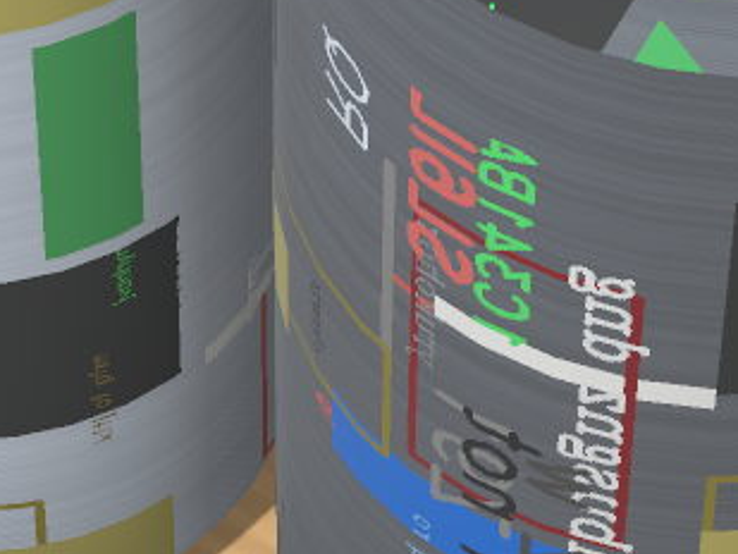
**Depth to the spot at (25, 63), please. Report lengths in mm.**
486 mm

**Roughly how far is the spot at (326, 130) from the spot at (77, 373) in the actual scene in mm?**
58 mm

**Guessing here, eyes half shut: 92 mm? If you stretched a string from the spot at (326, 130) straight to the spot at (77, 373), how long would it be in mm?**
58 mm

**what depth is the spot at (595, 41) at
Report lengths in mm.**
439 mm

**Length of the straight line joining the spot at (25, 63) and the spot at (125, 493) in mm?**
72 mm

